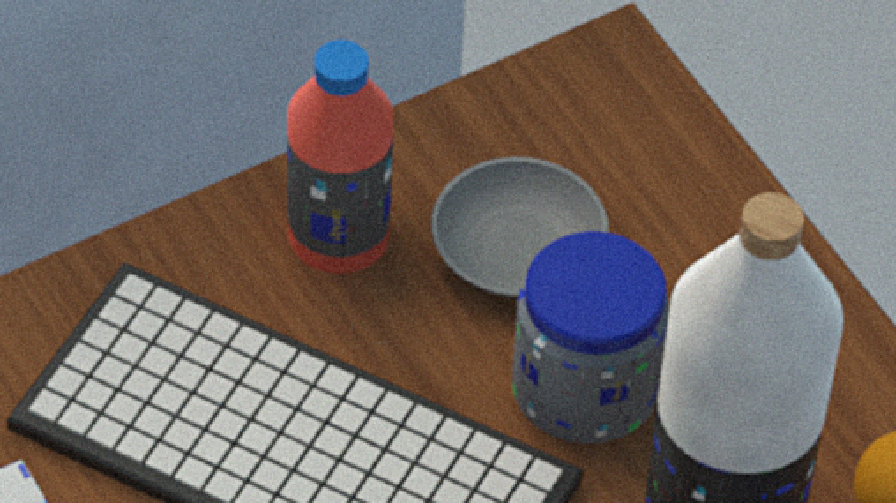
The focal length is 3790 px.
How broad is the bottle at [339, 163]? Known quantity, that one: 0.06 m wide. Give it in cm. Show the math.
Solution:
Real size = 6.0 cm (as stated)
No estimate is needed, so the answer is 6.0 cm.
